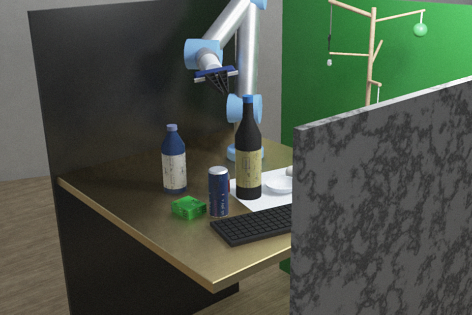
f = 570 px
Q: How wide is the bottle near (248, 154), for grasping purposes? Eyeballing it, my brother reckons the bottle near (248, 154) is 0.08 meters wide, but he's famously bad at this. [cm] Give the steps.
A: Depth ≈ 160.2 cm
Edges: (235, 147), (261, 147)
Apparent size = 261 - 235 = 26 px
Actual size = depth × apparent size / focal length = 160.2 × 26 / 570 = 7.3 cm
